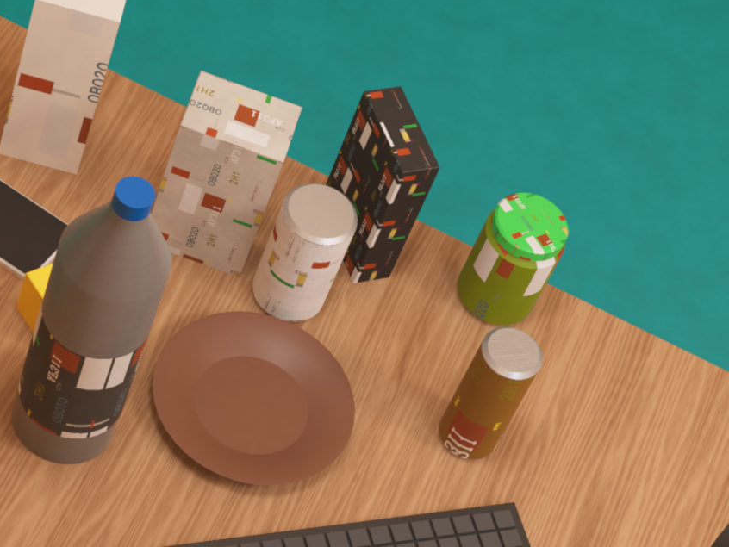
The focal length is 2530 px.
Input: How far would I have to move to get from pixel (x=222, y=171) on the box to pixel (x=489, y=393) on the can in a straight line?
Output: 0.29 meters
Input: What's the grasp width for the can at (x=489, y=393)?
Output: 0.05 meters
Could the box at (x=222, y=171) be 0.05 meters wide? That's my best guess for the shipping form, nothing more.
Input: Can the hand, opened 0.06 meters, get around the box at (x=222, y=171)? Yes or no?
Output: no
